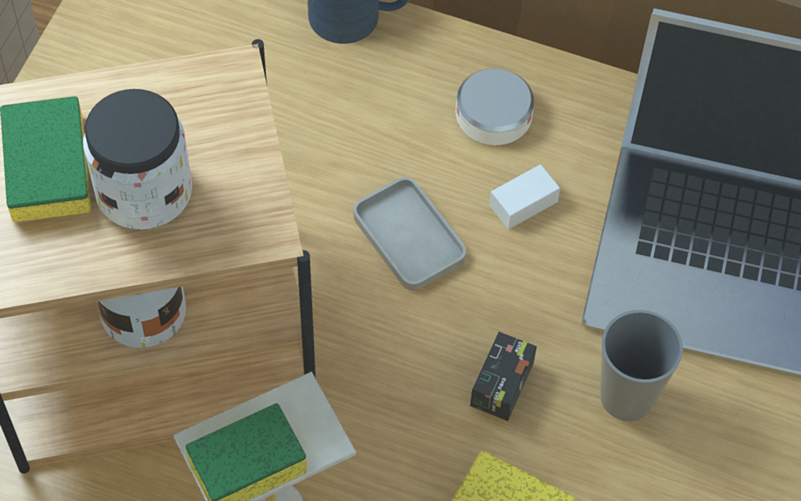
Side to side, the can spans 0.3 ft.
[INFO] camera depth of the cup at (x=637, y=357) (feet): 6.5
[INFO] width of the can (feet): 0.3
